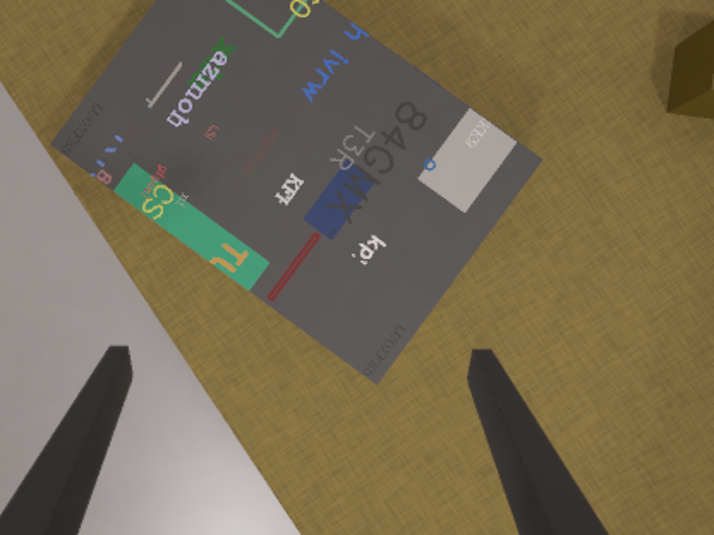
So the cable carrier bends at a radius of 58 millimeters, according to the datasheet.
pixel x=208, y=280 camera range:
335 millimeters
